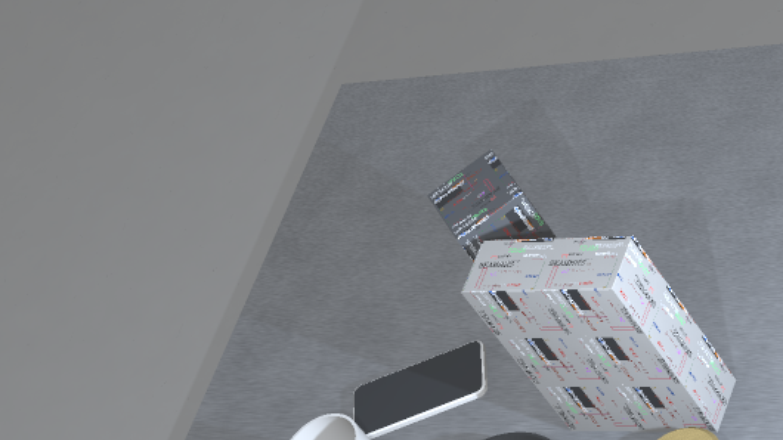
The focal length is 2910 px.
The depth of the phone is 2.8 metres.
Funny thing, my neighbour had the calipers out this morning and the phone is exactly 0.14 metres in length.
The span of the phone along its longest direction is 0.14 metres.
